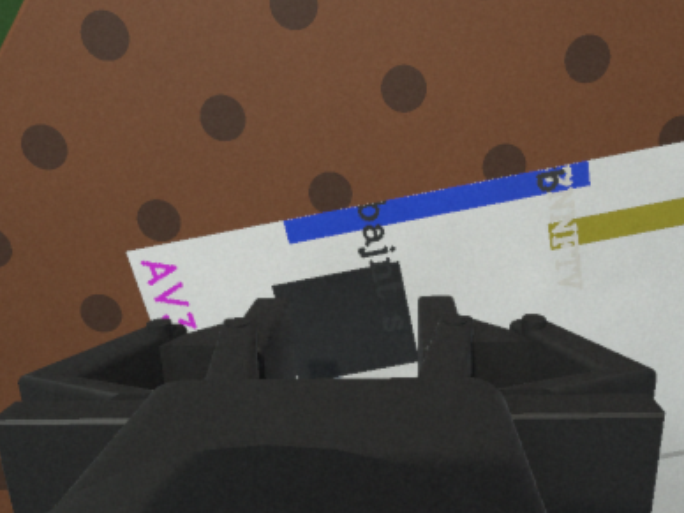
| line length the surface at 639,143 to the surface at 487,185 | 4 cm |
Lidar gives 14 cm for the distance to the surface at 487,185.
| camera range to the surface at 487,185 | 14 cm |
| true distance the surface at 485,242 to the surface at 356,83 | 5 cm |
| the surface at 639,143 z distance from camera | 13 cm |
